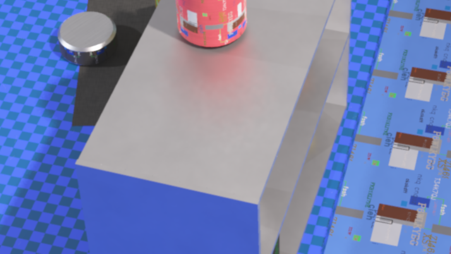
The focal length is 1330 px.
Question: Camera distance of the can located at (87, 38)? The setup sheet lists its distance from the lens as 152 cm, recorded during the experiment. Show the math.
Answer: Distance = 152.0 cm (your figure)
Answer: 152.0 cm
